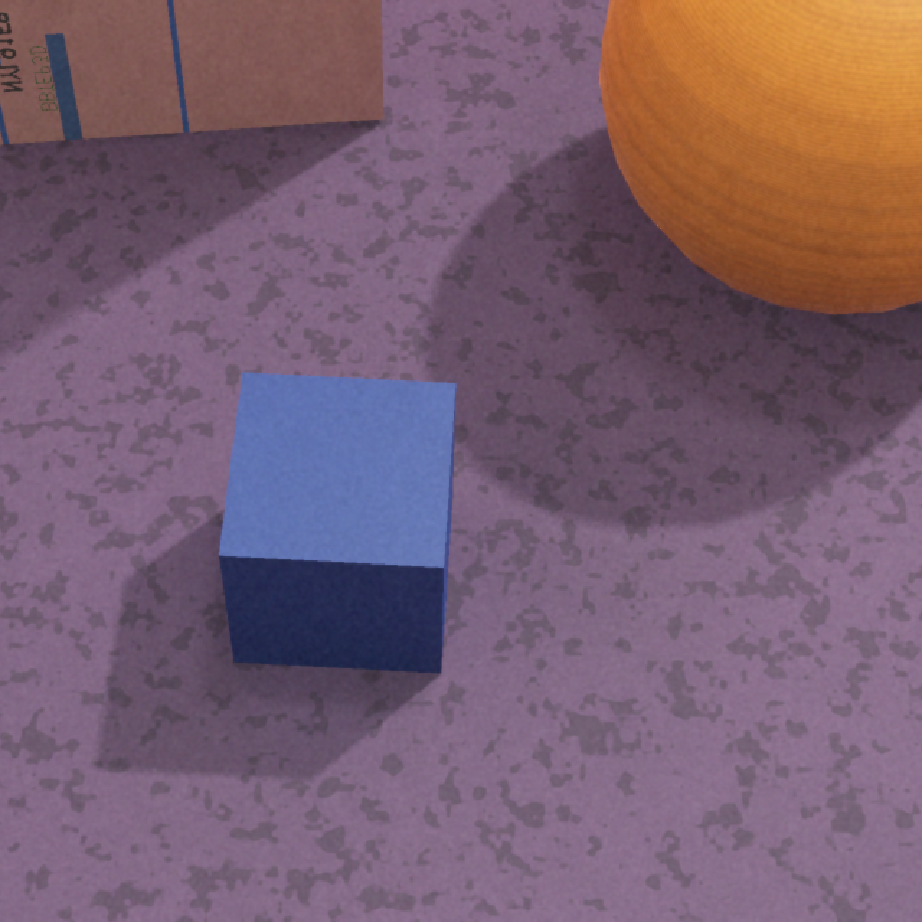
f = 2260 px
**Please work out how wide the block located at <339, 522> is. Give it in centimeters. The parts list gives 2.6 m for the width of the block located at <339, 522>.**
I think there's been a mix-up: it looks like 2.6 cm, not 2.6 m.

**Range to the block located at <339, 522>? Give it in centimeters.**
26 cm

